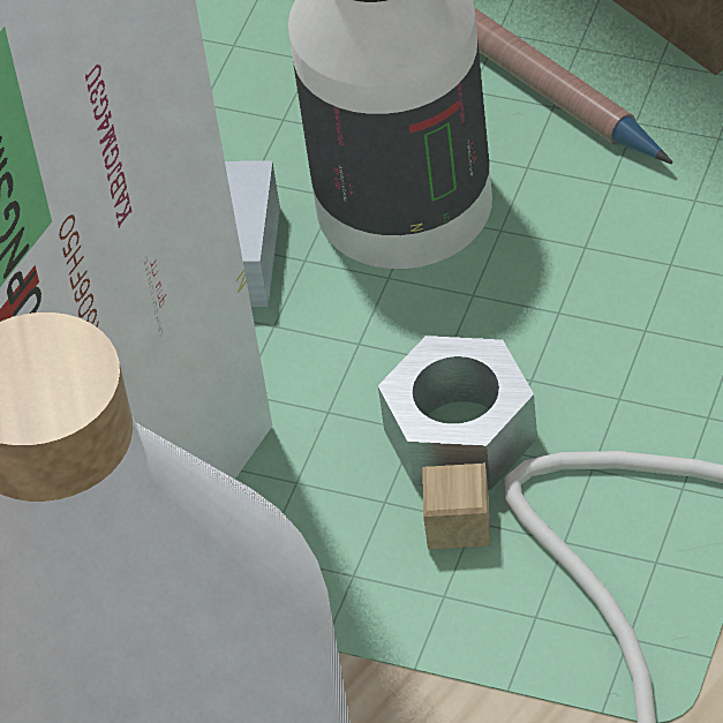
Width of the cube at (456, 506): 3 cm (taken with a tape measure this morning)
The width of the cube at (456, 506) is 3 cm.
